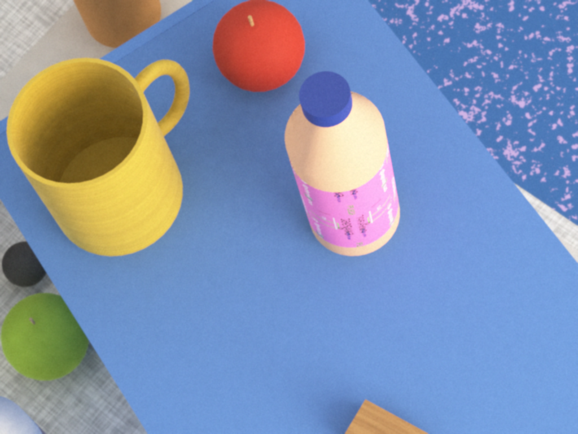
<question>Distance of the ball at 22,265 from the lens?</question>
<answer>1425 mm</answer>
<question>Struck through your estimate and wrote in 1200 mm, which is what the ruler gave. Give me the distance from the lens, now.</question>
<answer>1200 mm</answer>
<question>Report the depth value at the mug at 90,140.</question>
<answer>975 mm</answer>
